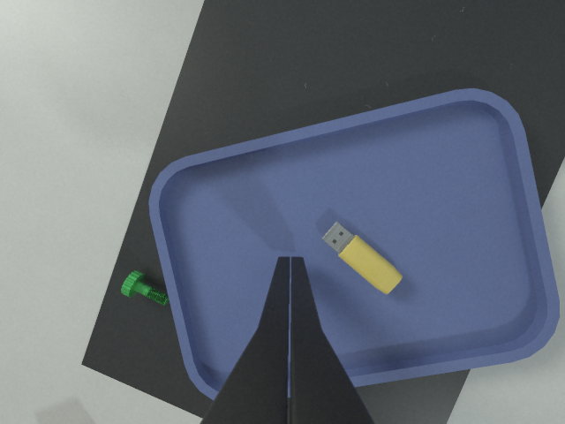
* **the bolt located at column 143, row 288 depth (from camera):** 191 millimetres
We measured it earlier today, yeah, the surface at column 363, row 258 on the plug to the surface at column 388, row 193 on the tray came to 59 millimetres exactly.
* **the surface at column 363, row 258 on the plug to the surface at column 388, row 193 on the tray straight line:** 59 millimetres
